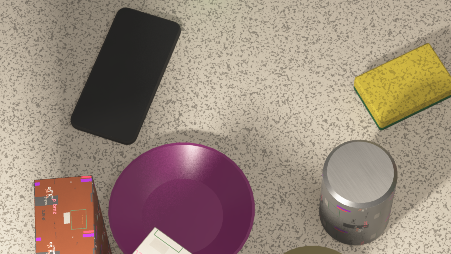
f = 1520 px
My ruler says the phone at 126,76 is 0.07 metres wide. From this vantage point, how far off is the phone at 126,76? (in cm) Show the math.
Real size ≈ 7.0 cm (from the question)
Endpoints: (94, 62), (157, 88)
Size in pixels = sqrt((157 - 94)^2 + (88 - 62)^2) = 68 px
Depth = focal length * real size / size in pixels = 1520 * 7.0 / 68 = 156.5 cm
